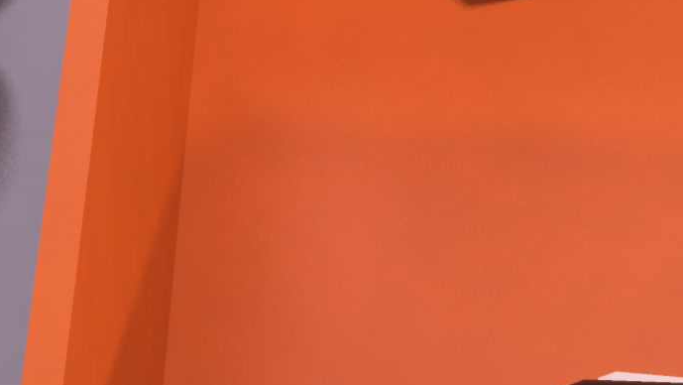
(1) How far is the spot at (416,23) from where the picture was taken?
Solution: ~45.9 inches
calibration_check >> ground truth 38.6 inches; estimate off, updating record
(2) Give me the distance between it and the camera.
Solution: 38.6 inches
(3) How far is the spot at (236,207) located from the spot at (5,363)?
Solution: ~3.5 inches
